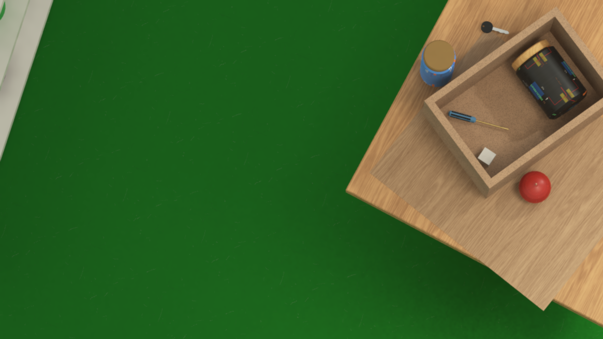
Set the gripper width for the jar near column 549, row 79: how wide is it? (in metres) ~0.09 metres.
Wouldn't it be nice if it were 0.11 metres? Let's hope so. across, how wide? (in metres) ~0.09 metres.
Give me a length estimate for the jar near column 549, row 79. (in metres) ~0.14 metres.
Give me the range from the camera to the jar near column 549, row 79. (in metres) ~4.2 metres.
